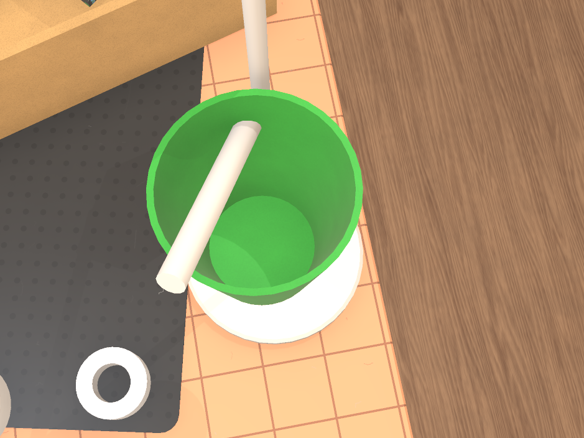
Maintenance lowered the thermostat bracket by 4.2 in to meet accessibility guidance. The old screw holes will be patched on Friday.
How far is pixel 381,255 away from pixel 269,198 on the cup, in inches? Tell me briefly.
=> About 48.3 in, straight-line.
